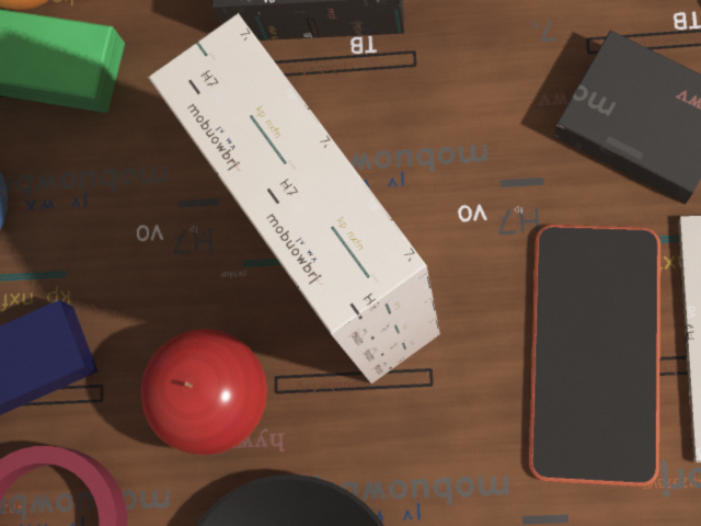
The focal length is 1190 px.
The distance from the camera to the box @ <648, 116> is 74 centimeters.
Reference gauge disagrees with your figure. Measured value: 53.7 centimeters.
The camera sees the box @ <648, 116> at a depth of 53.7 centimeters.
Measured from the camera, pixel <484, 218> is 55.7 centimeters away.
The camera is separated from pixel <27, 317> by 54.9 centimeters.
